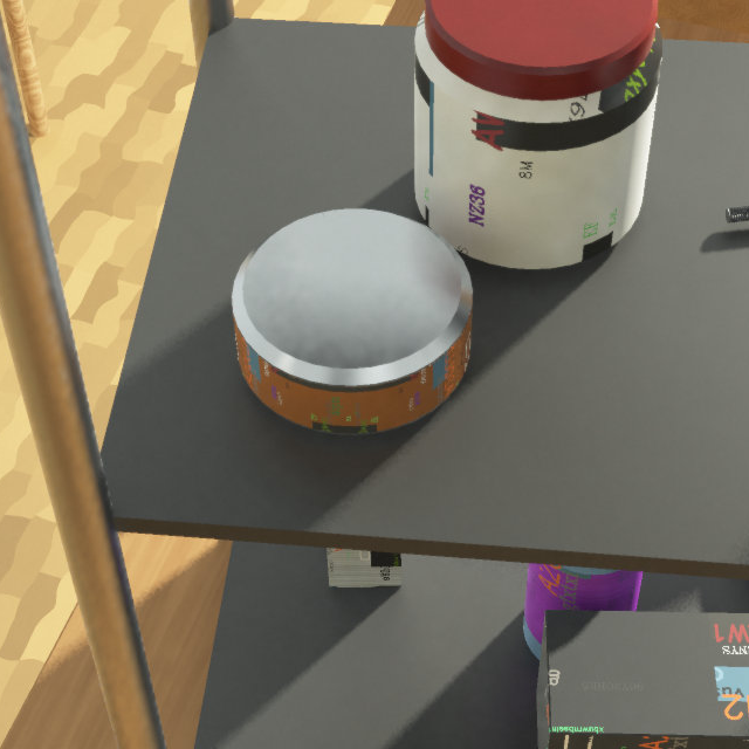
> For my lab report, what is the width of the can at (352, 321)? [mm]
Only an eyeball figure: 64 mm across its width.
In reality, the can at (352, 321) is 82 mm wide.
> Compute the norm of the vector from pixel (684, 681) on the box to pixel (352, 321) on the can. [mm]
From pixel (684, 681) on the box to pixel (352, 321) on the can it is 275 mm.
